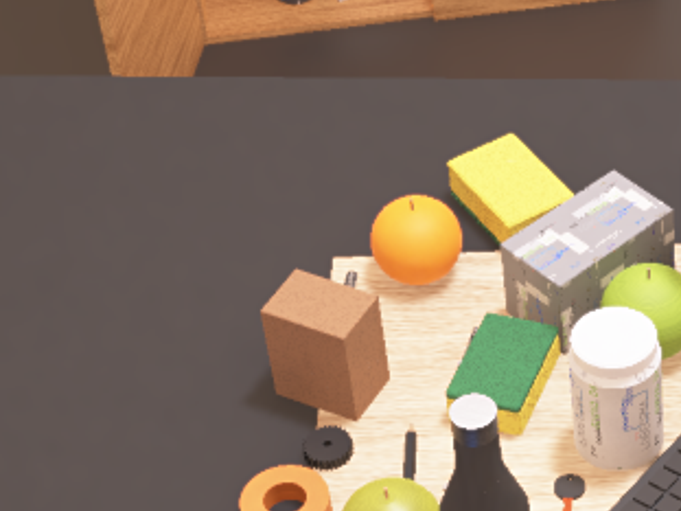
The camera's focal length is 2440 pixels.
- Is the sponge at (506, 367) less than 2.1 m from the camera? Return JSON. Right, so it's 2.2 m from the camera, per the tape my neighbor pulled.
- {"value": false}
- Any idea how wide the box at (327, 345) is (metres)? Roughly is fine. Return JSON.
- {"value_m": 0.1}
